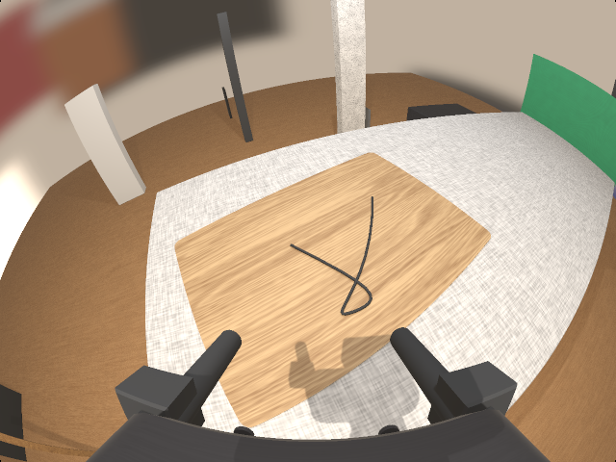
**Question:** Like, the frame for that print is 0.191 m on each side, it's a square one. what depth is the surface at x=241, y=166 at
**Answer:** 0.605 m.

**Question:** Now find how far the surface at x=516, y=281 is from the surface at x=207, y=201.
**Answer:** 0.657 m.

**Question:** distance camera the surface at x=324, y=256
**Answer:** 0.384 m.

